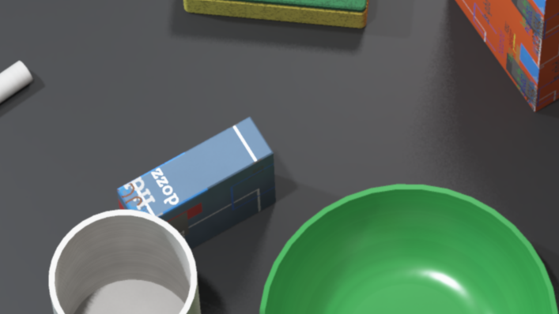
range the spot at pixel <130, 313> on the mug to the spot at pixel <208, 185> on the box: 0.1 m
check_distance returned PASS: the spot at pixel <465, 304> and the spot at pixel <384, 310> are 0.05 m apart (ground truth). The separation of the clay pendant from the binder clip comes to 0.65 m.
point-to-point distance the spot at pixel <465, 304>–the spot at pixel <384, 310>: 0.05 m
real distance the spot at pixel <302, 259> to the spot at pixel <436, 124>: 0.13 m
